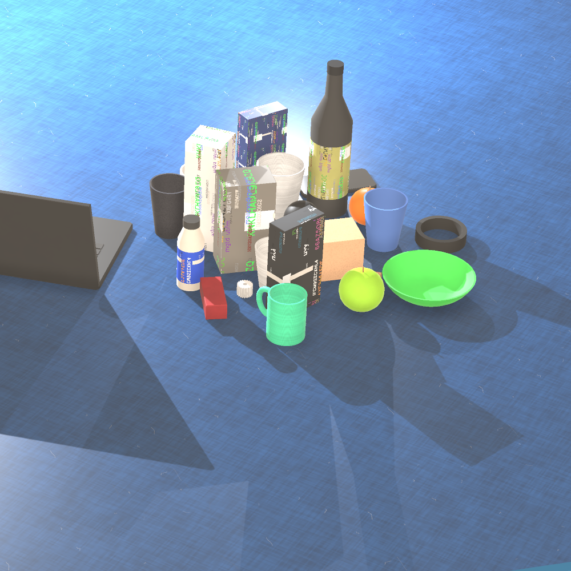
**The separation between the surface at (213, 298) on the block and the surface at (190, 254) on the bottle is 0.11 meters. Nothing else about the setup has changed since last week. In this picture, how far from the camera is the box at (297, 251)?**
approx. 4.53 meters

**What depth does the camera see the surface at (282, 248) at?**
approx. 4.49 meters

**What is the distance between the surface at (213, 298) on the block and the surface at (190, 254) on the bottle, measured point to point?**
0.11 meters

